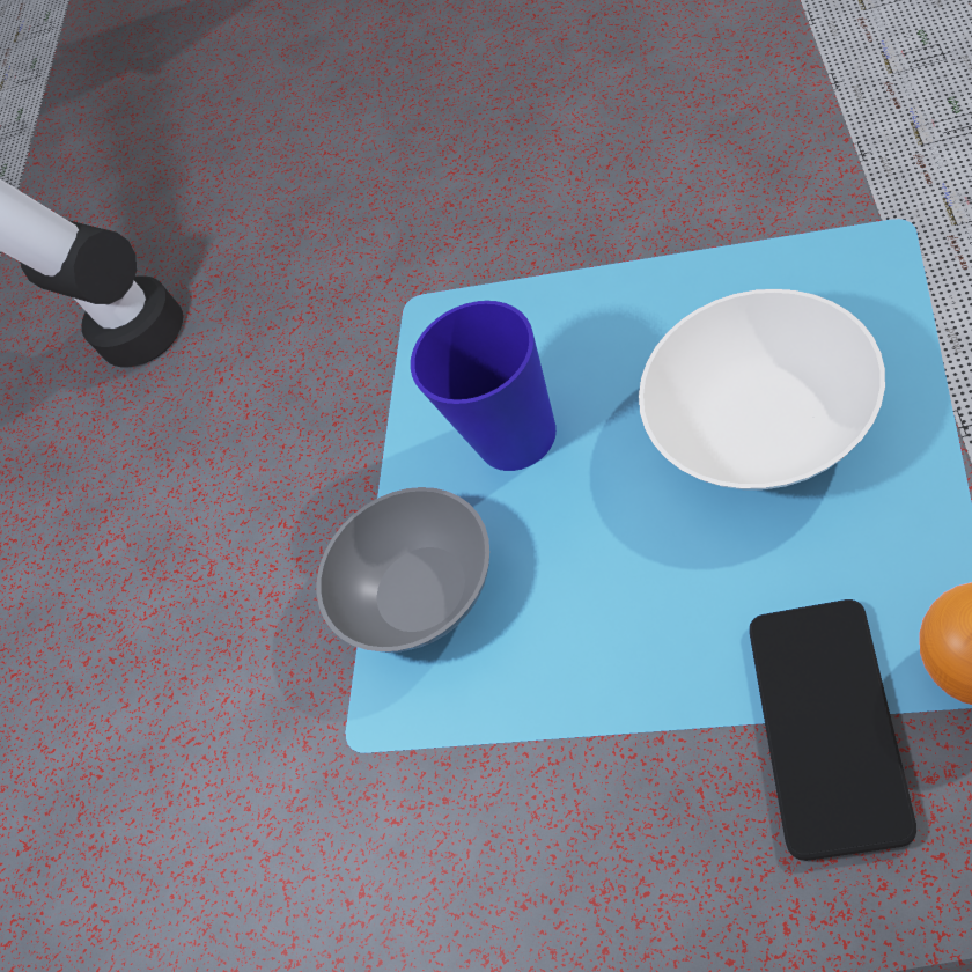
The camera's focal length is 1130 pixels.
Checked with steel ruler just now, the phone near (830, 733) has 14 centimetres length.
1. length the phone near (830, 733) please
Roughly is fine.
14 centimetres
